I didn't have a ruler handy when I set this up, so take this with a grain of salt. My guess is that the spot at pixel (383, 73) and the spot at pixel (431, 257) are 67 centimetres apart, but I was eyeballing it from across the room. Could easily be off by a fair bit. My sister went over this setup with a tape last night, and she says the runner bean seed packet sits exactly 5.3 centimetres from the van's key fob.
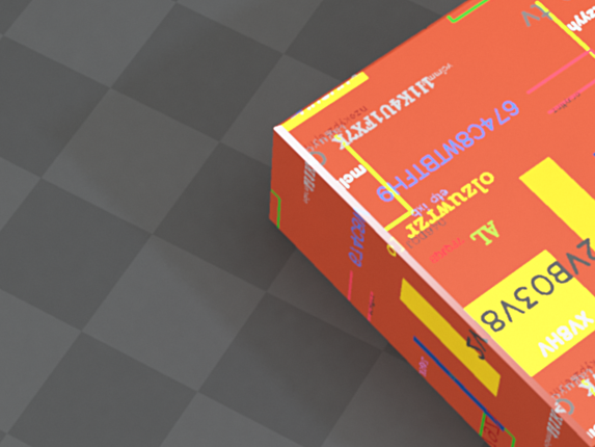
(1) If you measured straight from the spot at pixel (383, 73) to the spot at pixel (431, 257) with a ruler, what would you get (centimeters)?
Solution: 3.5
